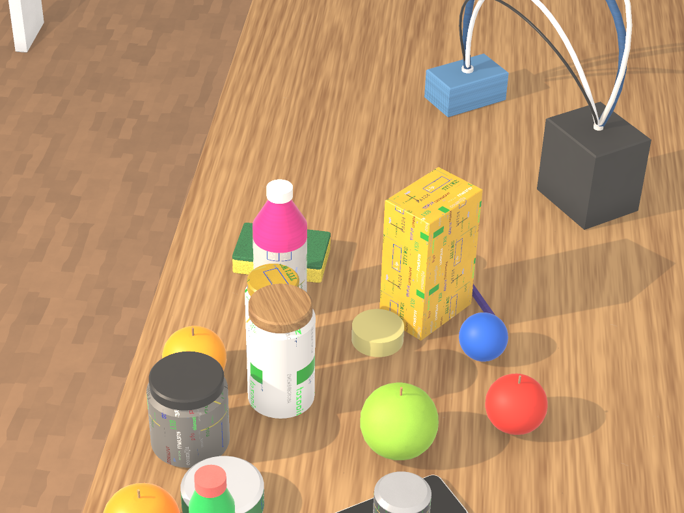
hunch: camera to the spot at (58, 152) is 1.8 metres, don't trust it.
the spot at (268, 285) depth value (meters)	1.5
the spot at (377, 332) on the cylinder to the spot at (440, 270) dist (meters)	0.1
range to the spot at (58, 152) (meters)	3.4
